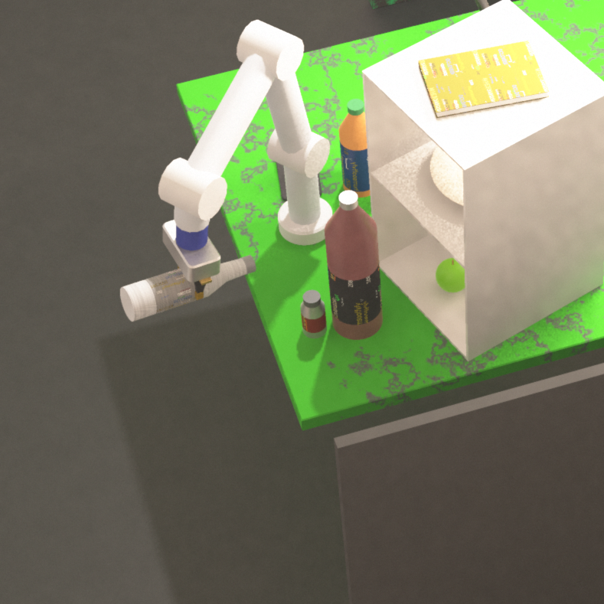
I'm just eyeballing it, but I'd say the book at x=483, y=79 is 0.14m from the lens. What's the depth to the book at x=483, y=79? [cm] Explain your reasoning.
Actual span ≈ 18.8 cm
Opposite edges: (426, 89), (540, 68)
Apparent span = sqrt((540 - 426)^2 + (89 - 68)^2) = 116 px
Focal length ≈ 2140 px
Distance = focal length * actual span / apparent span = 2140 * 18.8 / 116 = 346.8 cm
